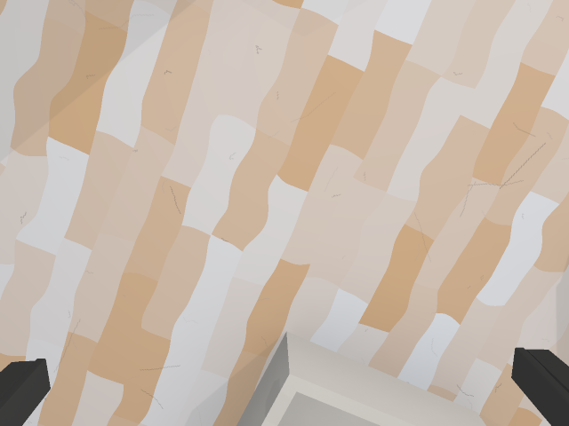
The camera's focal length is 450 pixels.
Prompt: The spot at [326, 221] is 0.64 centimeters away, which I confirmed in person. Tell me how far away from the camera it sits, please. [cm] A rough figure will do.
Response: It looks closer to 17 centimeters, so I'd double-check that 0.64 centimeters.

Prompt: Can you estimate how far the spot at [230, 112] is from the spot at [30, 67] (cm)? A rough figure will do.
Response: 7 centimeters.

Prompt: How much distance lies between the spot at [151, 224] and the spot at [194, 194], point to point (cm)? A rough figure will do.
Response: 2 centimeters.

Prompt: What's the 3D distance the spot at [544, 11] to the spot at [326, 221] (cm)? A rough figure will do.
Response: 10 centimeters.

